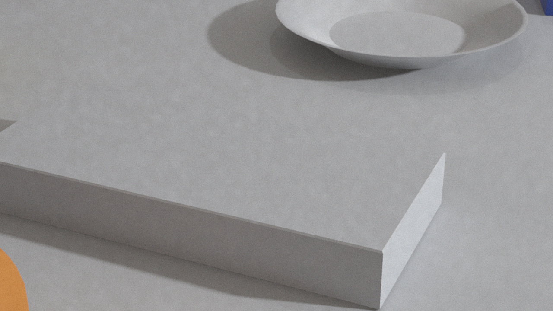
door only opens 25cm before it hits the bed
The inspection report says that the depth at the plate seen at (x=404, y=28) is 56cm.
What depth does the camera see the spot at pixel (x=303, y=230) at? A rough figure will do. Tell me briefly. It's 33cm away.
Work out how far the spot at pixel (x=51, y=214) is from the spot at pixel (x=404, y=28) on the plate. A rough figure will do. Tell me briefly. Straight line: 26cm.
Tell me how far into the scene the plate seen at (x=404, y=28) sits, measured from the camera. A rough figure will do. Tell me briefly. Using the given value, 56cm.
